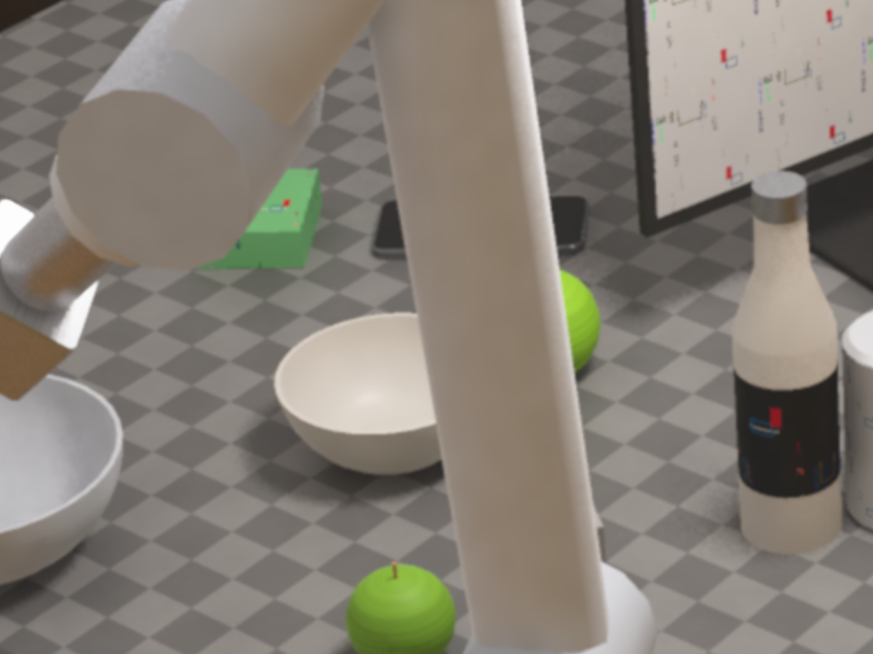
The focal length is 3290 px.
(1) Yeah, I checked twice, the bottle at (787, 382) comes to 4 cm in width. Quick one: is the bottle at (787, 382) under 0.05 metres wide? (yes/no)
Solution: Yes.
